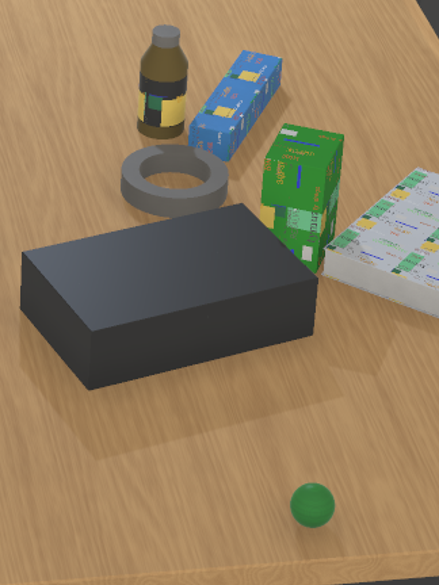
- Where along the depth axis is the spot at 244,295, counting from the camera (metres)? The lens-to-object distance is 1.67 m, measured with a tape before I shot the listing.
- 1.67 m
